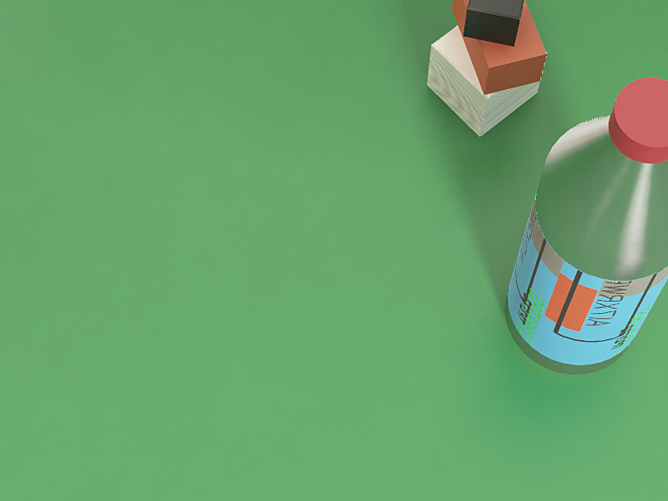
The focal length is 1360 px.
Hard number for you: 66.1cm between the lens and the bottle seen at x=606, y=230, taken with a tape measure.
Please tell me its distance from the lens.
Depth: 66.1cm.

